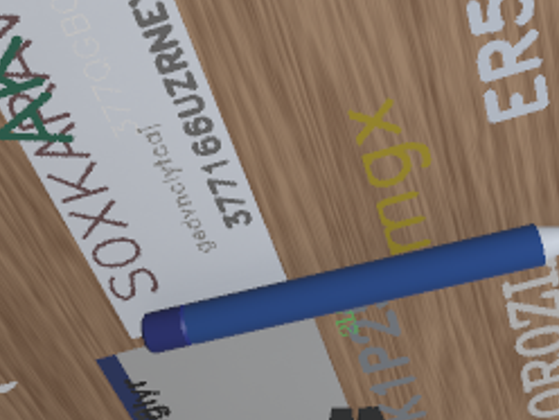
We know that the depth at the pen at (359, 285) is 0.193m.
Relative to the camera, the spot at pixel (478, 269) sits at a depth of 0.19m.
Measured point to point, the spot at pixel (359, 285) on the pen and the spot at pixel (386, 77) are 0.051m apart.
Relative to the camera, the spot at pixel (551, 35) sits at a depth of 0.169m.
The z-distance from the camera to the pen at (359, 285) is 0.193m.
